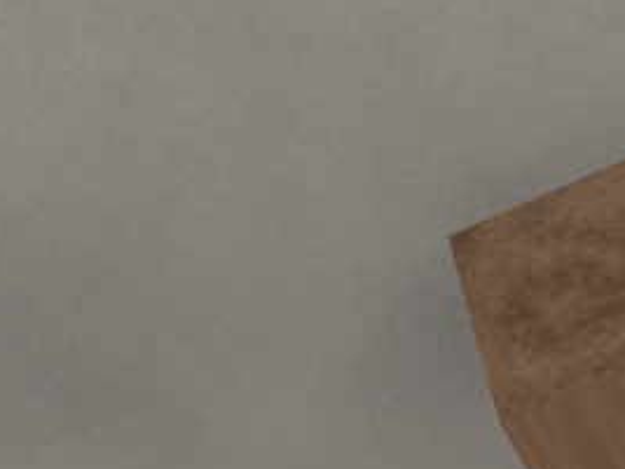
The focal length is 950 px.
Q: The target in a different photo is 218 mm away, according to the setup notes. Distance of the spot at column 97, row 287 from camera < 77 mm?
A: No
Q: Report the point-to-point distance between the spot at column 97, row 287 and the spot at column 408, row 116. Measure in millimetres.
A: 35 mm
